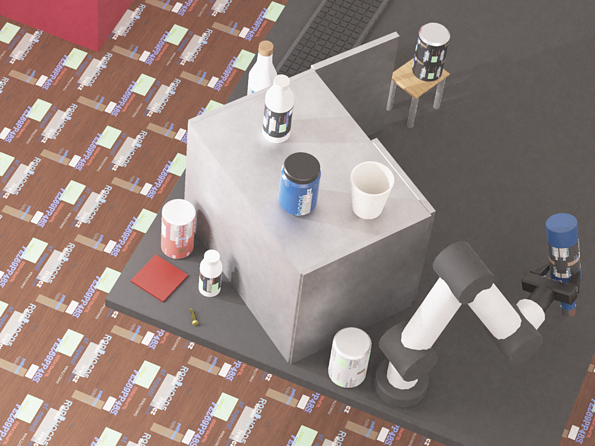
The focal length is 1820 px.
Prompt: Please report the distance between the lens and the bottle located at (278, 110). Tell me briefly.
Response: That's 3.46m.

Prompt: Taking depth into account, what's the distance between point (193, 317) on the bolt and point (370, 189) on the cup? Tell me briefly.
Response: approx 0.46m

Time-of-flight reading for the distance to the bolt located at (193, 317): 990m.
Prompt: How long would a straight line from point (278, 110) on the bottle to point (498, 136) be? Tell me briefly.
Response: Looks like 0.71m.

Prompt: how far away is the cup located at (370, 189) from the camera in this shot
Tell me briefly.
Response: It's about 3.45m away.

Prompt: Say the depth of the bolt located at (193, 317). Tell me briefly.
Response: It looks closer to 3.63m, so I'd double-check that 990m.

